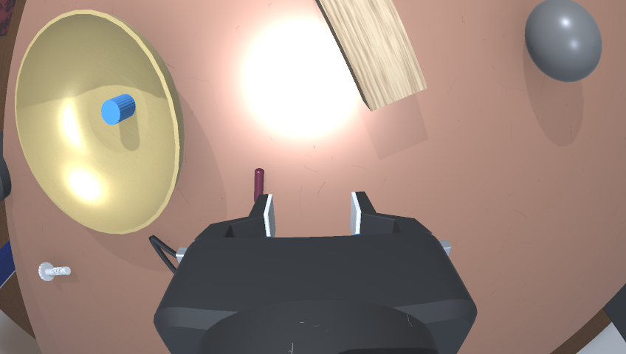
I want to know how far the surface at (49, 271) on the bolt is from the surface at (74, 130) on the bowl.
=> roughly 255 mm
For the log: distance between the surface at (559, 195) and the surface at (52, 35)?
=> roughly 501 mm
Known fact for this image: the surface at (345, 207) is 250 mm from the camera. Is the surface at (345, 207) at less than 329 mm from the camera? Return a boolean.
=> true
